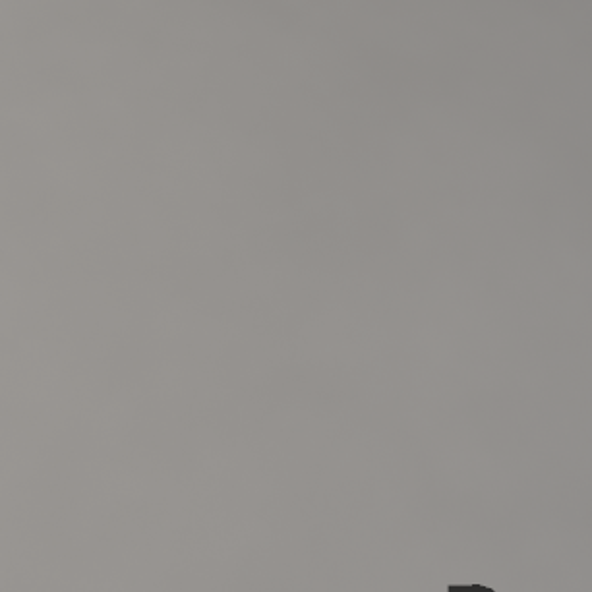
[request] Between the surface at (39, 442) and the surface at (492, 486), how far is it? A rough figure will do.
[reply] 12 centimetres
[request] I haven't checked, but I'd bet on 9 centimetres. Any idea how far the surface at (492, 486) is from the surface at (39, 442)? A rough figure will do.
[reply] 12 centimetres
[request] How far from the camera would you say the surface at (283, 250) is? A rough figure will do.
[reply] 22 centimetres
